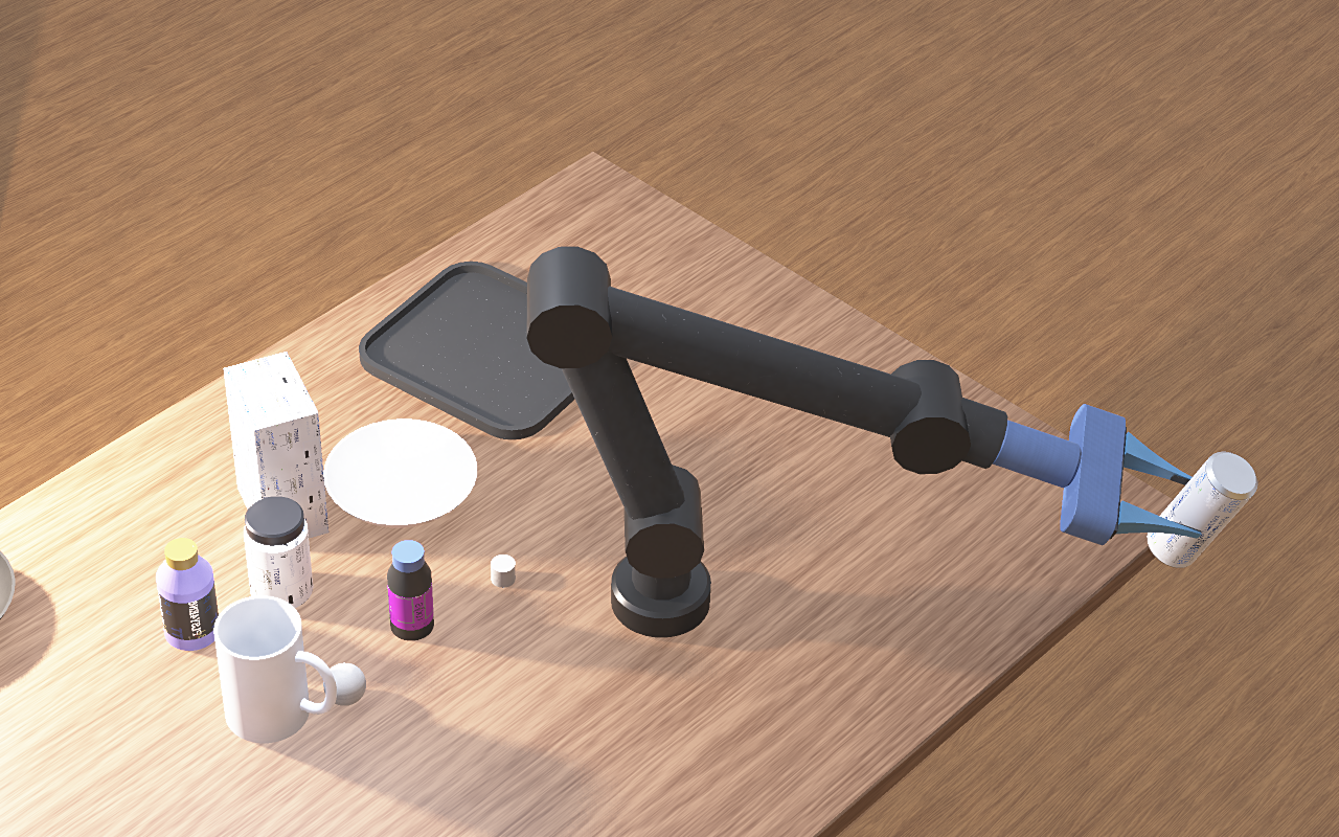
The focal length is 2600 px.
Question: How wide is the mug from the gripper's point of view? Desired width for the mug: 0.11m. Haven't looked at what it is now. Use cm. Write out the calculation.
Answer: Depth ≈ 235.0 cm
Edge pixels: (222, 692), (302, 646)
Span in the image = √((302 − 222)² + (692 − 646)²) = 92 px
True span = depth × span in the image / focal length = 235.0 × 92 / 2600 = 8.3 cm
